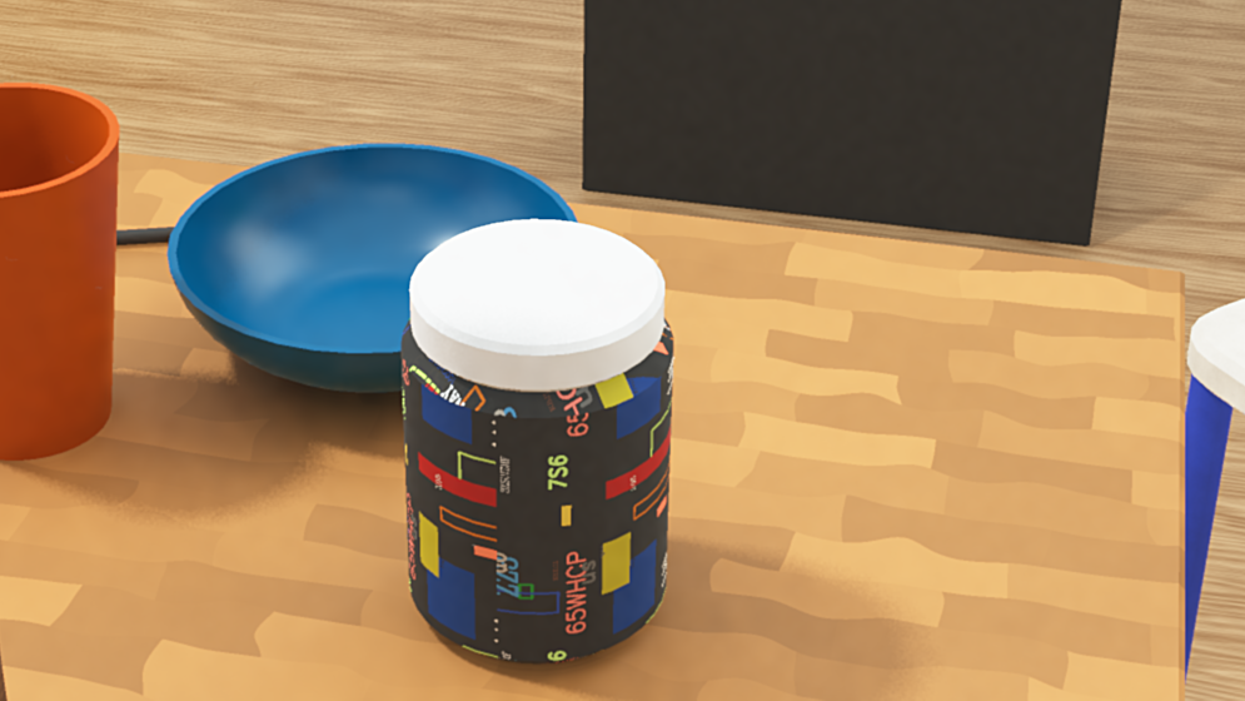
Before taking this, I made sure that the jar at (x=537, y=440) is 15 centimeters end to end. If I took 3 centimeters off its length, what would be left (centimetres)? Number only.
12
